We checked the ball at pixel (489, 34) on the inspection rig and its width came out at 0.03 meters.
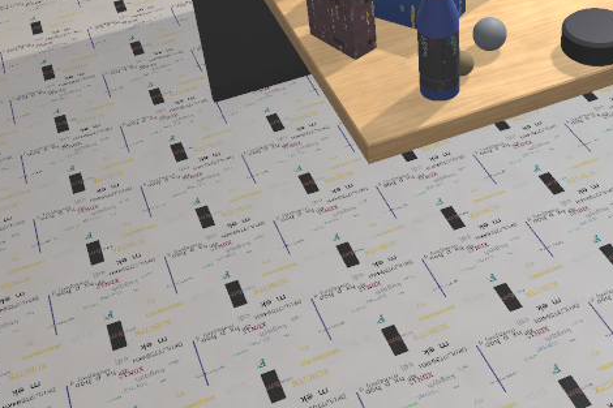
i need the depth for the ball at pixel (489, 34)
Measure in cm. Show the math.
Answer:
Actual size: about 3.0 cm (your figure)
Edges: (472, 33), (506, 33)
Size in the image = 506 - 472 = 34 px
Focal length: about 980 px
Depth = focal length * actual size / size in the image = 980 * 3.0 / 34 = 86.5 cm
